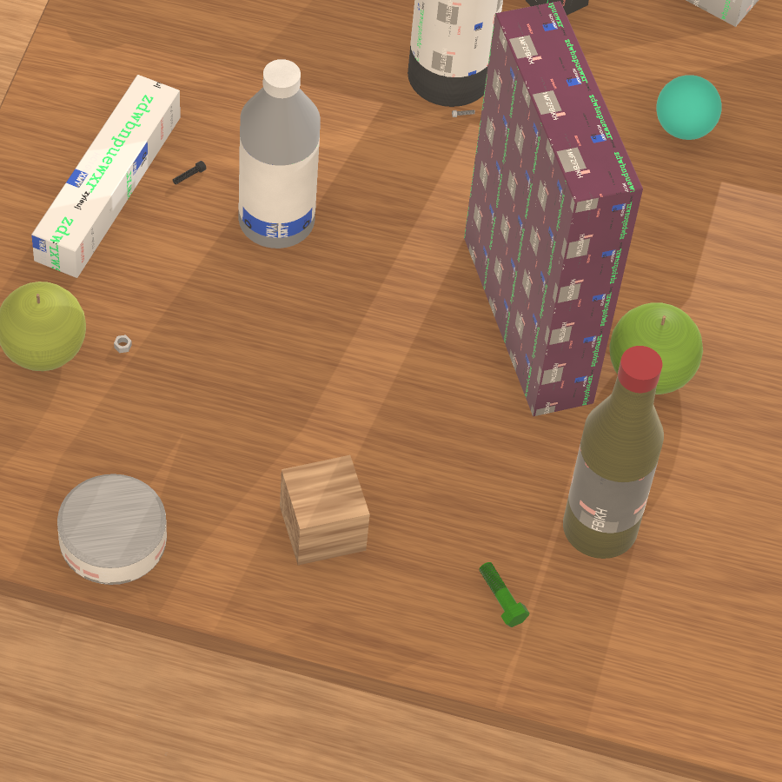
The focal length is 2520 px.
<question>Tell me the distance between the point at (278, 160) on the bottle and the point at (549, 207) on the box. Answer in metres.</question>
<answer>approx. 0.27 m</answer>
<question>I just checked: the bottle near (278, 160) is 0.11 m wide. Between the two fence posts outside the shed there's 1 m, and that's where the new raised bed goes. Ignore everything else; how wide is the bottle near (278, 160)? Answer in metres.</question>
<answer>0.11 m</answer>
